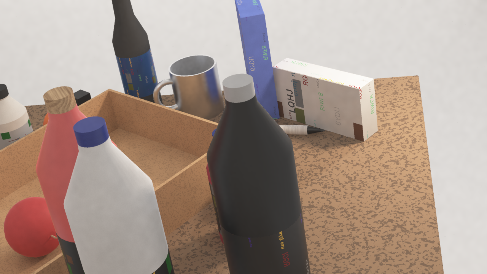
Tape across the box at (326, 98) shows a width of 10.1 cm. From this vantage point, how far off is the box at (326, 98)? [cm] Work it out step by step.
True size = 10.1 cm (from the question)
Edges: (318, 127), (332, 68)
Size in the image = √((332 - 318)² + (127 - 68)²) = 61 px
Focal length ≈ 840 px
Depth = focal length × true size / size in the image = 840 × 10.1 / 61 = 139.1 cm
